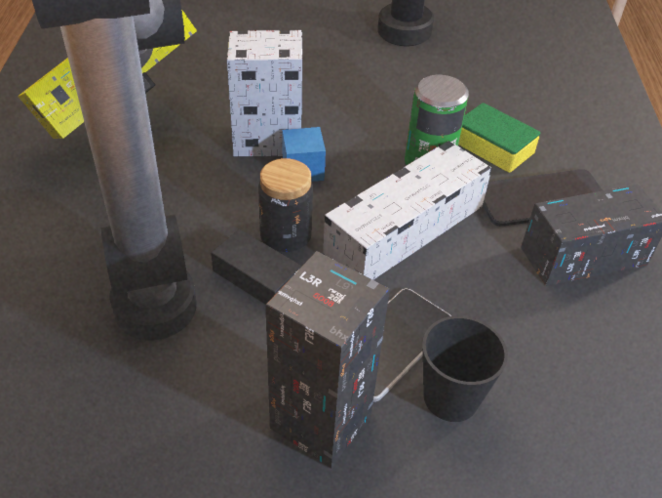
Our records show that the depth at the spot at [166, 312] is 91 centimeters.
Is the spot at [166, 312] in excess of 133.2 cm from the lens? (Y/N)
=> N
